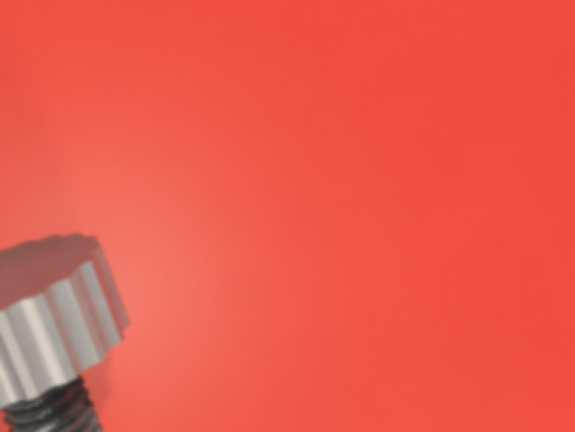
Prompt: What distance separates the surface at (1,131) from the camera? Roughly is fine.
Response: 23 cm

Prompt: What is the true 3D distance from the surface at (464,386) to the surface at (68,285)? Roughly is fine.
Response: 11 cm

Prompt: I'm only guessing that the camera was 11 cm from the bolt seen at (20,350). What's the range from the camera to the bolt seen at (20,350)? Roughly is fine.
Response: 20 cm

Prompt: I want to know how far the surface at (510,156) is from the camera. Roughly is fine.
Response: 24 cm

